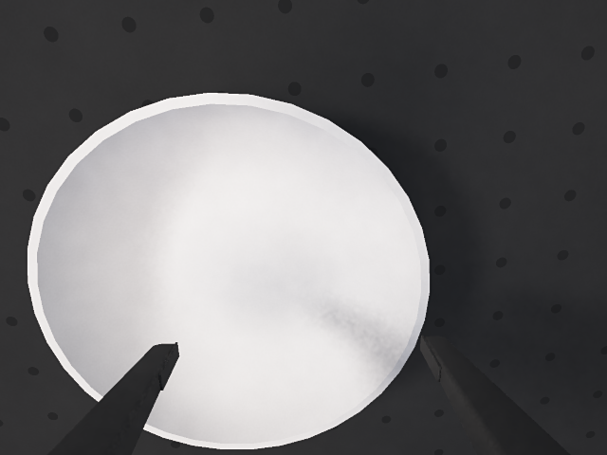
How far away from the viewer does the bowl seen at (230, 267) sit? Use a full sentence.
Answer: The bowl seen at (230, 267) has a depth from the camera of 156 millimeters.
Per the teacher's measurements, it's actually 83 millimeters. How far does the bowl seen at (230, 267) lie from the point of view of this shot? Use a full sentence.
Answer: Relative to the camera, the bowl seen at (230, 267) sits at a depth of 83 millimeters.
